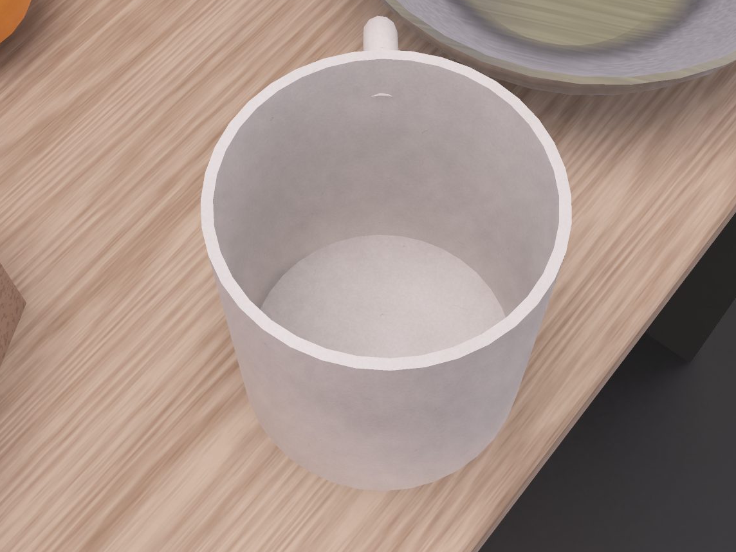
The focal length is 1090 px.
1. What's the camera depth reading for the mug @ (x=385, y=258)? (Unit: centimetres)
36.7 centimetres
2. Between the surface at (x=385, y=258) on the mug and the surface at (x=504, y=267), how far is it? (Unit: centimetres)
4.6 centimetres
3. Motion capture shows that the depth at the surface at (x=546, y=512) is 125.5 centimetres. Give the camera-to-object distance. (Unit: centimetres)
125.5 centimetres
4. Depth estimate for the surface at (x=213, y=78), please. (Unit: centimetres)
40.6 centimetres
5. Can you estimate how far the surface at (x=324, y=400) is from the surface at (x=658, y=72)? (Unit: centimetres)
18.9 centimetres
